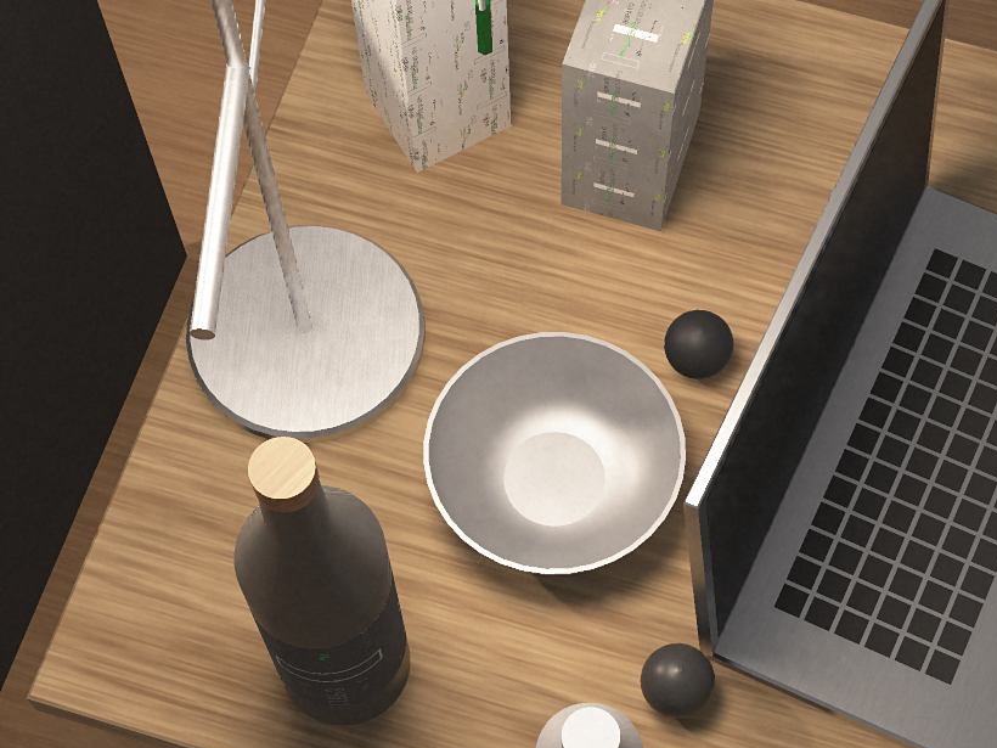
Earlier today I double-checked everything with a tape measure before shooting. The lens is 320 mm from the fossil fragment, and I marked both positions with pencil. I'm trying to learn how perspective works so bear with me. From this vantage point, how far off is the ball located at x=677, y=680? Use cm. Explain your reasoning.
Physical span ~ 4.1 cm
Endpoints: (641, 681), (714, 681)
Apparent span = 714 - 641 = 73 px
Focal length ~ 2010 px
Depth = focal length * physical span / apparent span = 2010 * 4.1 / 73 = 112.9 cm
